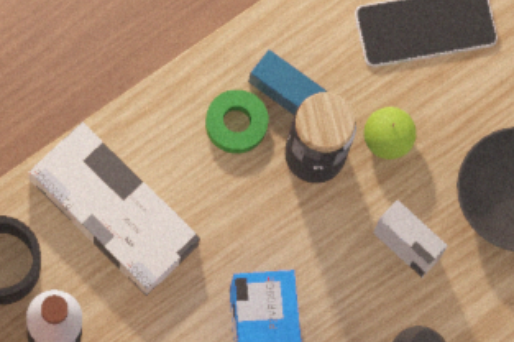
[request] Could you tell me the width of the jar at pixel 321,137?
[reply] 0.07 m
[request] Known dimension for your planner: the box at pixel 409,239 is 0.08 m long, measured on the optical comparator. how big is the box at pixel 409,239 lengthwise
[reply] 0.08 m
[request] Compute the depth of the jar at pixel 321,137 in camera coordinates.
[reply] 3.15 m
